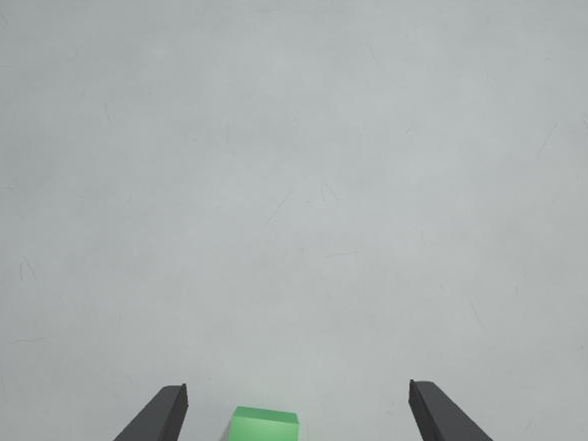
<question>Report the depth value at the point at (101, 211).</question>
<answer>23.4cm</answer>
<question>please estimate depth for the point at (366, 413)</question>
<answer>21.1cm</answer>
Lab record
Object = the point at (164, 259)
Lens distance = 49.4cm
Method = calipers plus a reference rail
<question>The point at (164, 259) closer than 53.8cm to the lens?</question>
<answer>yes</answer>
